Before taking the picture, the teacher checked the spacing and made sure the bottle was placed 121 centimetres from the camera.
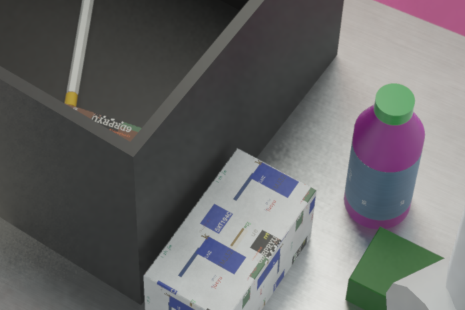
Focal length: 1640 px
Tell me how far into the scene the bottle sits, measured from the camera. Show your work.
Depth = 121.0 cm (from the question)
There's nothing to calculate: the depth is 121.0 cm.
